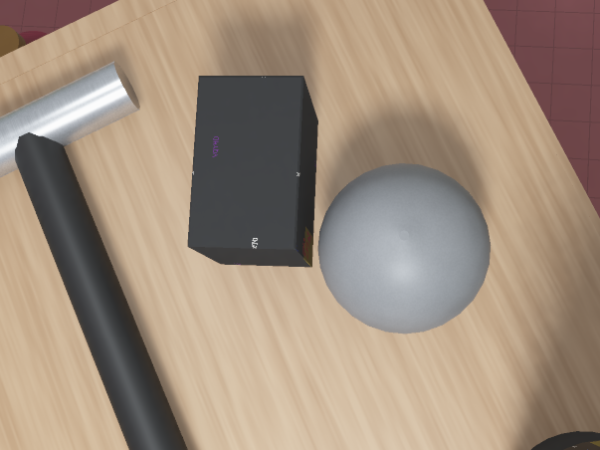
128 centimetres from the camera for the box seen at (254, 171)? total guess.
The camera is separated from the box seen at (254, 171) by 33 centimetres.
